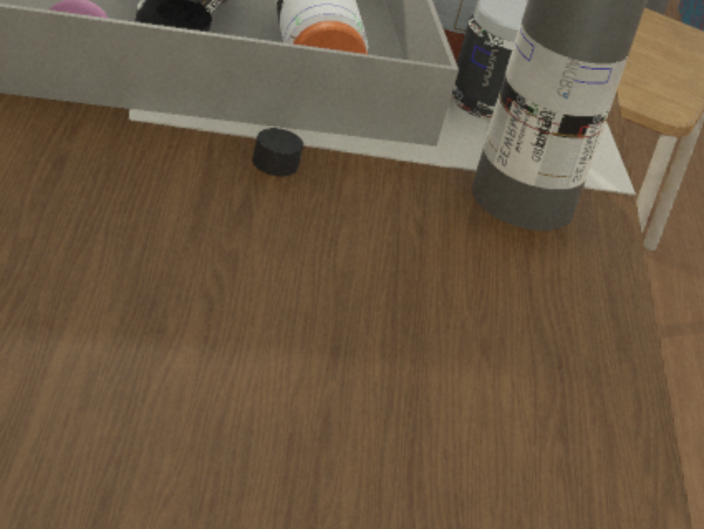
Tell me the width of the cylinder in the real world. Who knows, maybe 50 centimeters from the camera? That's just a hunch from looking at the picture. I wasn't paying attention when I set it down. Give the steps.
Depth ≈ 128.0 cm
Edges: (256, 147), (301, 158)
Span in pixels = √((301 − 256)² + (158 − 147)²) = 46 px
Focal length ≈ 1640 px
True span = depth × span in pixels / focal length = 128.0 × 46 / 1640 = 3.6 cm
